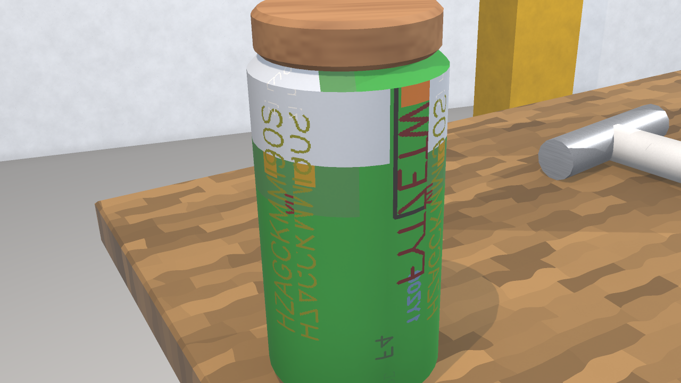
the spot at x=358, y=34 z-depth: 208 millimeters
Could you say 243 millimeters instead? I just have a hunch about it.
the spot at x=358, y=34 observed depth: 208 millimeters
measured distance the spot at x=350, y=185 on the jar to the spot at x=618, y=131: 302 millimeters
